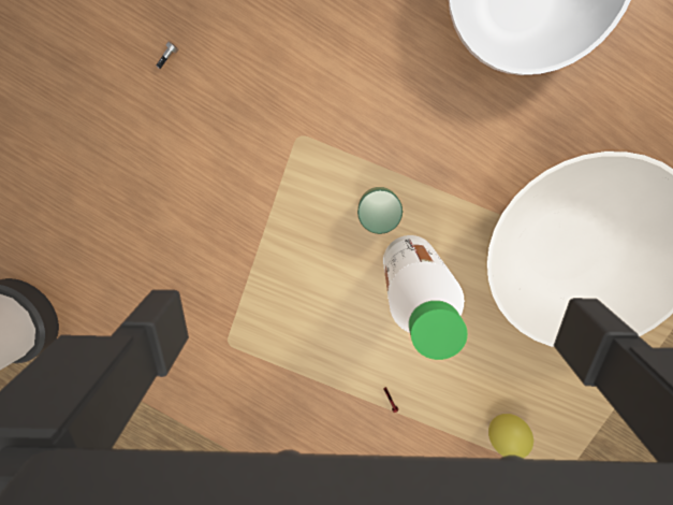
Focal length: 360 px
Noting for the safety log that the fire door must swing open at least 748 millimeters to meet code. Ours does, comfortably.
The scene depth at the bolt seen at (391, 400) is 368 millimeters.
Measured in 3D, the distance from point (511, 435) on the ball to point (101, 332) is 425 millimeters.
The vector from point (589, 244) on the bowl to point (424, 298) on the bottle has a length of 201 millimeters.
